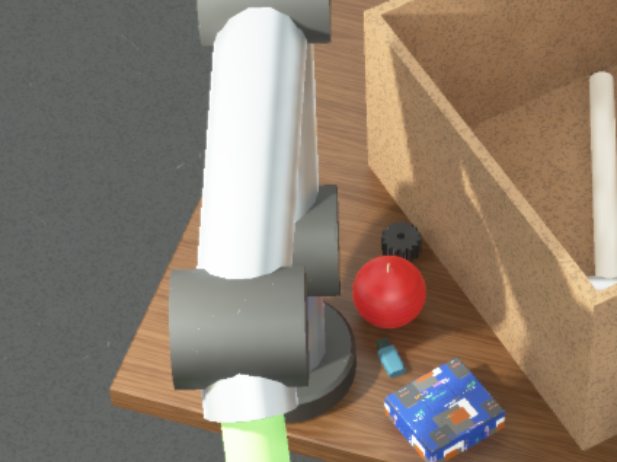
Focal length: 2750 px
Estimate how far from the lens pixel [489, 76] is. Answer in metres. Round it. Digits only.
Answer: 2.7
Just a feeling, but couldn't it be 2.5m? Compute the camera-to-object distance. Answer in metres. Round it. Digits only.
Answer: 2.7
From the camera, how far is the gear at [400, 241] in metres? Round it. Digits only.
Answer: 2.7
